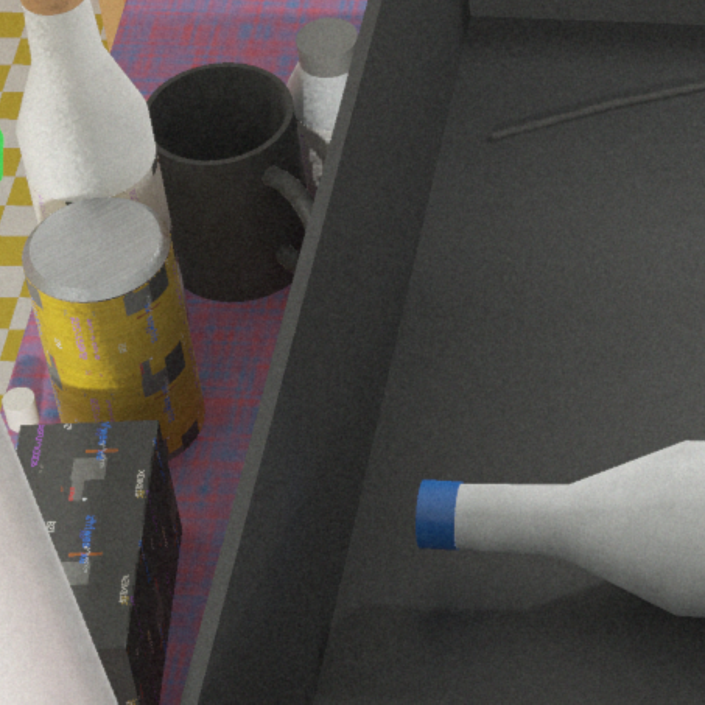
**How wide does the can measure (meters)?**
0.06

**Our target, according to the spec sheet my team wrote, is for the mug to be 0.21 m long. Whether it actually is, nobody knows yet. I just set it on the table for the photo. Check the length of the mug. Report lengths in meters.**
0.12

